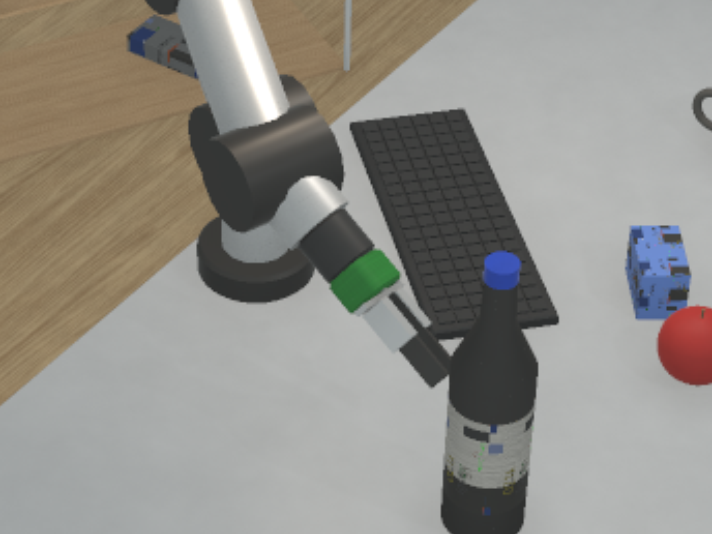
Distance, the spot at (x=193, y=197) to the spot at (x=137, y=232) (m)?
0.13 m.
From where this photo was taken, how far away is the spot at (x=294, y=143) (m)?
2.18 m.
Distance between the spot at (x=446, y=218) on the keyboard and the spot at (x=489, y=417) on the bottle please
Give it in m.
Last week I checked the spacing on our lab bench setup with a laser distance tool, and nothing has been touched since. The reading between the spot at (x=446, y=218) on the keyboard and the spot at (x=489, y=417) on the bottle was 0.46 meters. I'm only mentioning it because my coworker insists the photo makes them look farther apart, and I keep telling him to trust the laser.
0.46 m.
